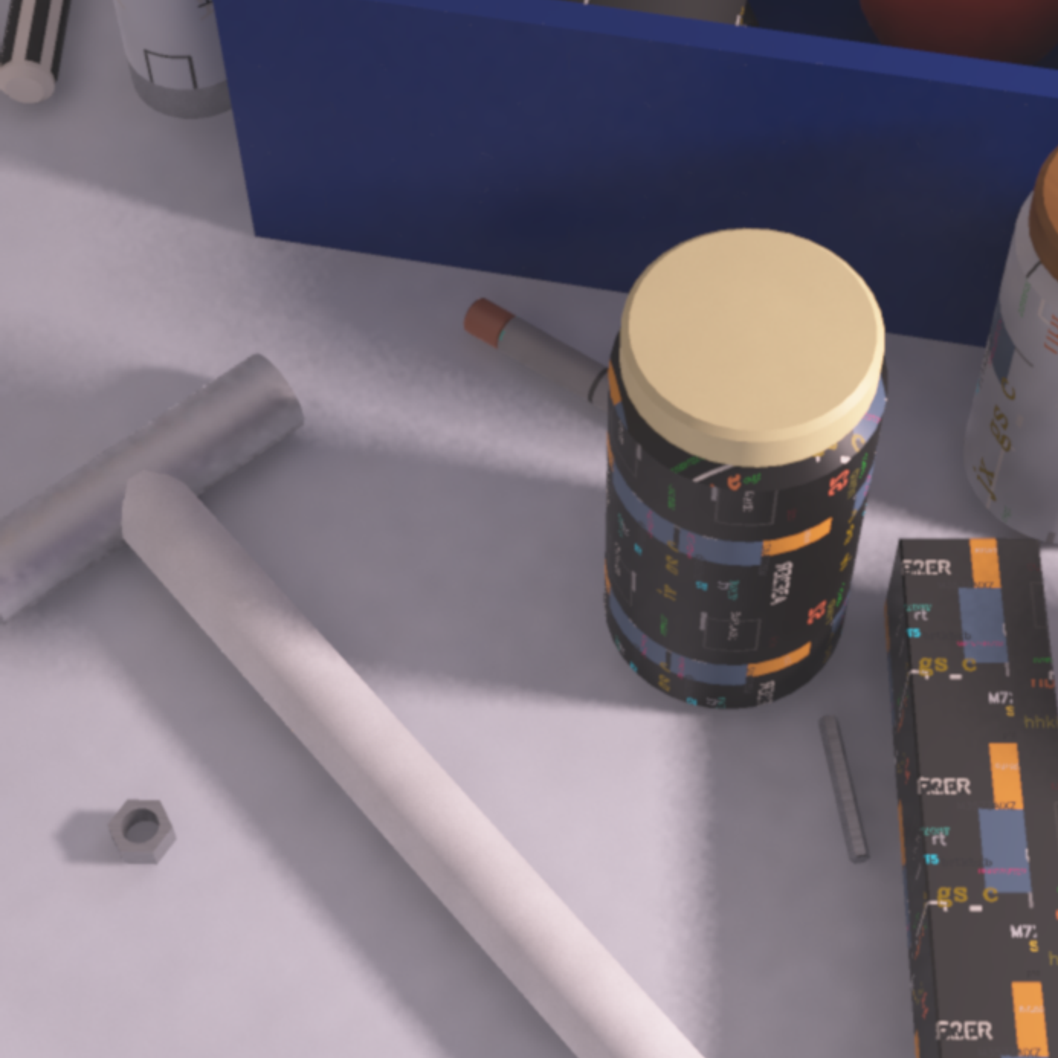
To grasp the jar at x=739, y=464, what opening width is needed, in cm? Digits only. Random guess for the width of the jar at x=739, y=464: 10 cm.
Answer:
7
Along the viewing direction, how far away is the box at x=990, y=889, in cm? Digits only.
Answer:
64
